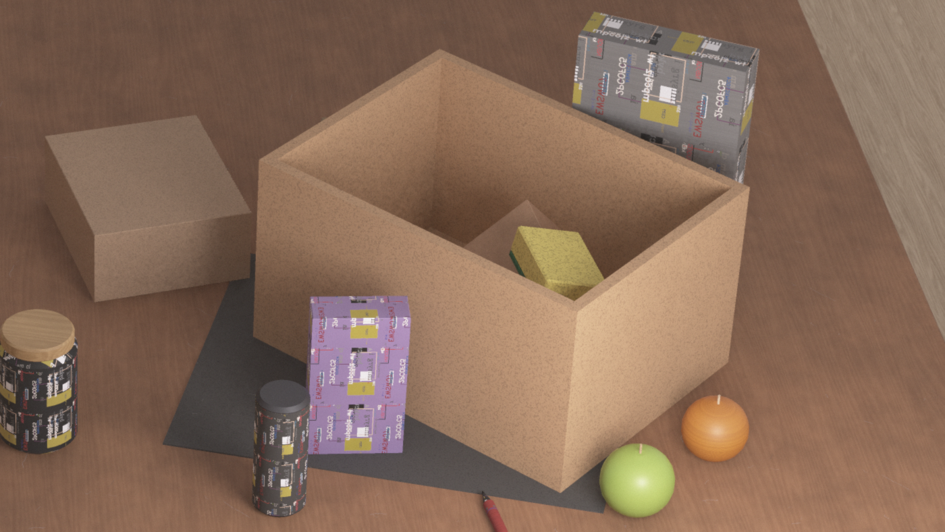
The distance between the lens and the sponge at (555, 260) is 360 centimetres.
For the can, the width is 5 centimetres.
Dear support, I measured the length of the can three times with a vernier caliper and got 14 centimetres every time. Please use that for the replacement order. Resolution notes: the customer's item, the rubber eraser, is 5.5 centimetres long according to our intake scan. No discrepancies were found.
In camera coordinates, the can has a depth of 349 centimetres.
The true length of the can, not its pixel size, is 14 centimetres.
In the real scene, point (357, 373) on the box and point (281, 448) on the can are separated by 13 centimetres, point to point.
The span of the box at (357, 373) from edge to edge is 10 centimetres.
